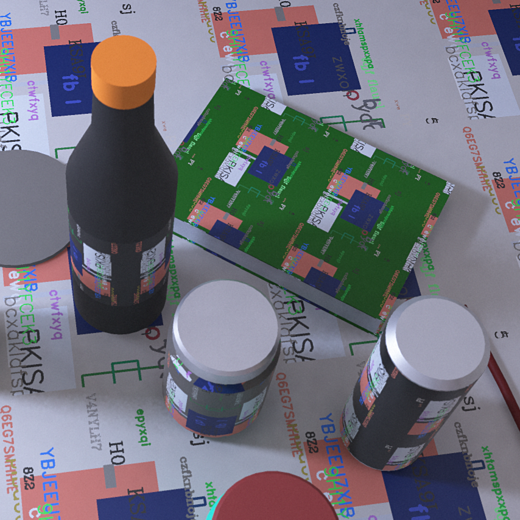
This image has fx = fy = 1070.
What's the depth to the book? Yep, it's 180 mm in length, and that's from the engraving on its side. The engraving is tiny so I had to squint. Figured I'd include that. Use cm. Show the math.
Real size = 18.0 cm (your figure)
Endpoints: (182, 142), (415, 261)
Size in pixels = √((415 − 182)² + (261 − 142)²) = 262 px
Distance = focal length × real size / size in pixels = 1070 × 18.0 / 262 = 73.5 cm
